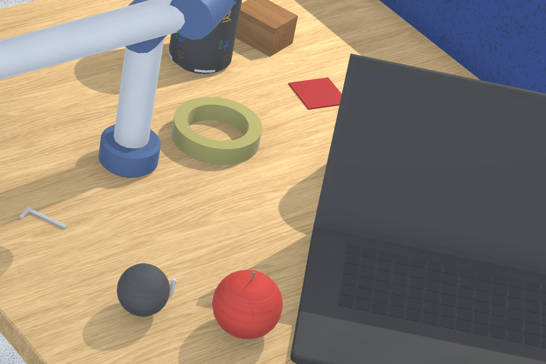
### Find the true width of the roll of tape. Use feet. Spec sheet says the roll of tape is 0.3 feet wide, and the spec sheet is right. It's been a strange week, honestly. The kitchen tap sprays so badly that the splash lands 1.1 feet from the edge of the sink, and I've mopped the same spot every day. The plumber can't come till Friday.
0.3 feet

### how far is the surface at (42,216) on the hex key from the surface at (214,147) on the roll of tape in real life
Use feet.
0.7 feet

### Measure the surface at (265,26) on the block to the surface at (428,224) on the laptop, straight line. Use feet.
1.2 feet

